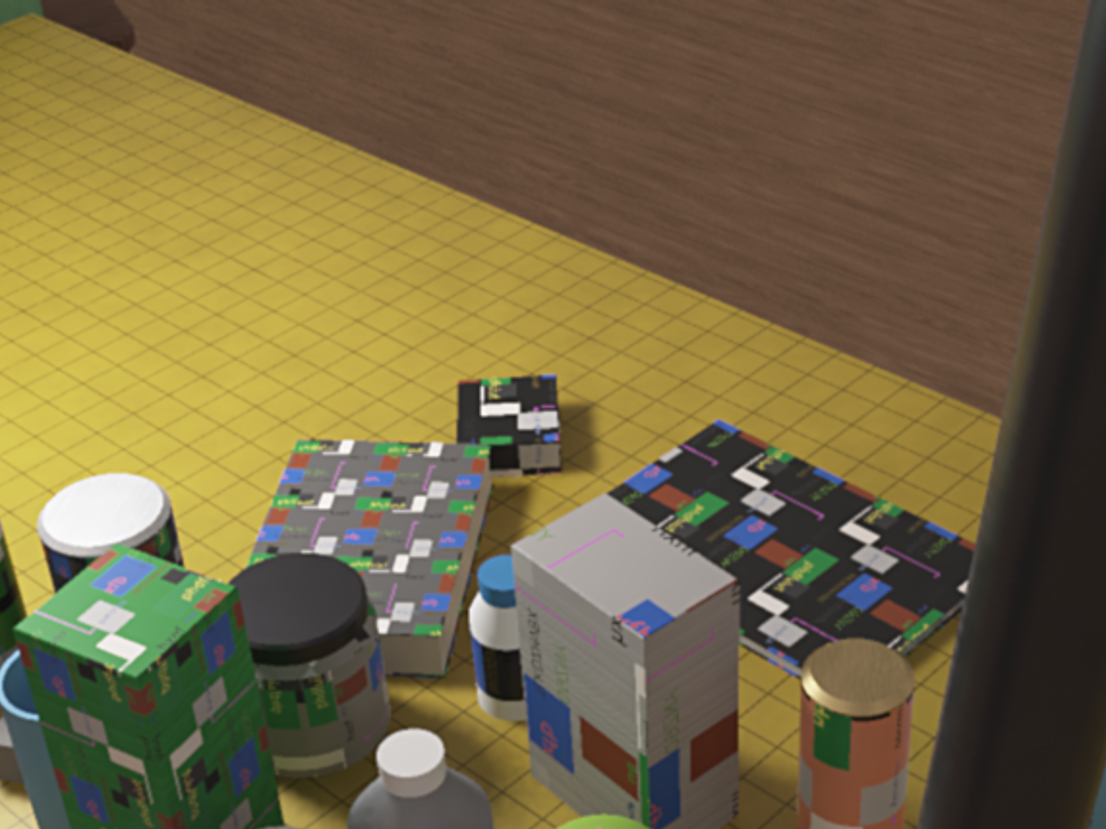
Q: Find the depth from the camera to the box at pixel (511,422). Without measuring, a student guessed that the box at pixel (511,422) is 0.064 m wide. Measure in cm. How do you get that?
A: Real span ~ 6.6 cm
Edges: (456, 429), (556, 424)
Span in pixels = sqrt((556 - 456)**2 + (429 - 424)**2) = 100 px
Focal length ~ 1910 px
Distance from the camera = focal length * real span / span in pixels = 1910 * 6.6 / 100 = 126.1 cm
